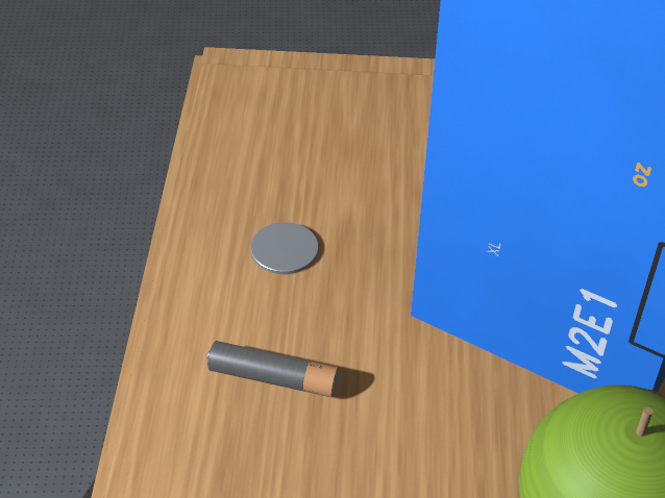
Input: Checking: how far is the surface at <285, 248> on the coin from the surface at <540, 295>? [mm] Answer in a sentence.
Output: Measured in 3D, the distance from the surface at <285, 248> on the coin to the surface at <540, 295> is 108 mm.
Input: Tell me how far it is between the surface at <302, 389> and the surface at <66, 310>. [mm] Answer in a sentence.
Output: From the surface at <302, 389> to the surface at <66, 310> it is 1688 mm.
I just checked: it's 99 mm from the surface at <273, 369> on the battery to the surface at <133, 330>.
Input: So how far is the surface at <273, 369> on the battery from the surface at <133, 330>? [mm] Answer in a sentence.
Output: The 3D distance between the surface at <273, 369> on the battery and the surface at <133, 330> comes to 99 mm.
